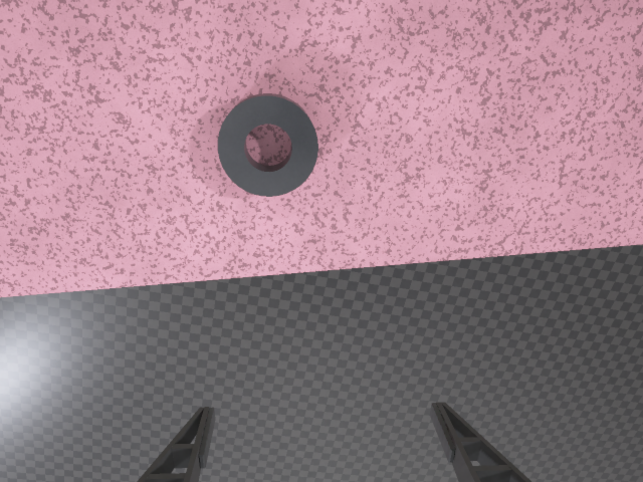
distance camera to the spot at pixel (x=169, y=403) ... 15.4 inches
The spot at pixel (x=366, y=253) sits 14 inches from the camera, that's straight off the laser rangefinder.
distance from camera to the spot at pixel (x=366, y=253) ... 14 inches
